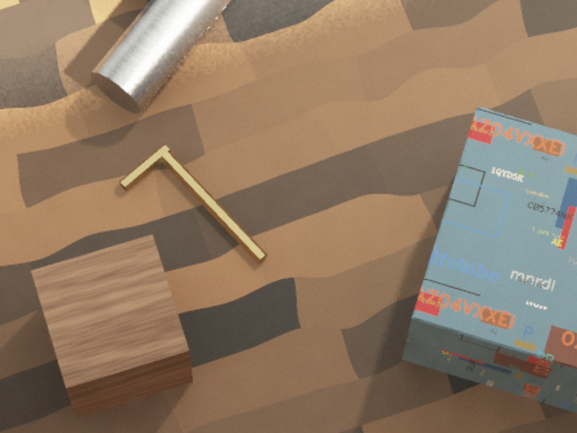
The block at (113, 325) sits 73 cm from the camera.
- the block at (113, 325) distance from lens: 73 cm
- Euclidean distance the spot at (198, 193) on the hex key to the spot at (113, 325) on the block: 7.4 cm
